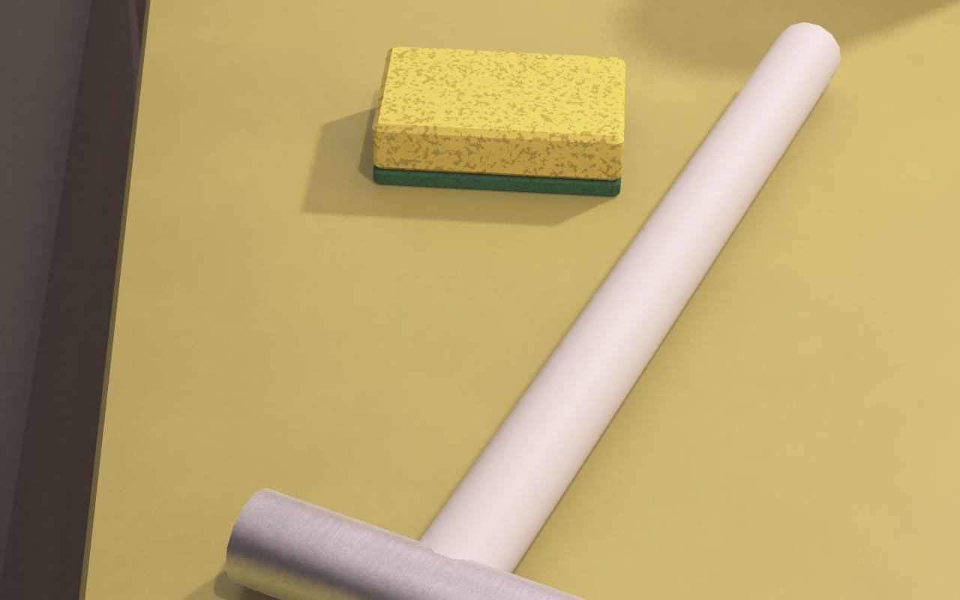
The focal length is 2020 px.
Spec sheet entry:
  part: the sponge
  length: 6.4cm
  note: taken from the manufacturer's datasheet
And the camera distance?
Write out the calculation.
Physical size = 6.4 cm (as stated)
Endpoints: (375, 115), (623, 127)
Size in the image = sqrt((623 - 375)^2 + (127 - 115)^2) = 248 px
Distance = focal length * physical size / size in the image = 2020 * 6.4 / 248 = 52.1 cm
